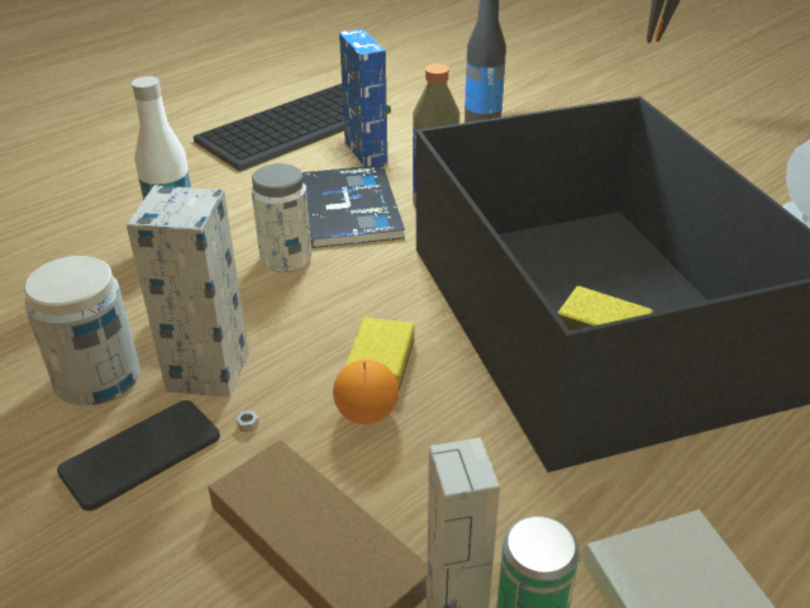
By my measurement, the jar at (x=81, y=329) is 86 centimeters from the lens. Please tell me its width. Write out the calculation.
Depth ≈ 86.0 cm, as given
Opposite edges: (39, 345), (125, 315)
Size in pixels = √((125 − 39)² + (345 − 315)²) = 91 px
Focal length ≈ 870 px
True size = depth × size in pixels ÷ focal length = 86.0 × 91 ÷ 870 = 9.0 cm
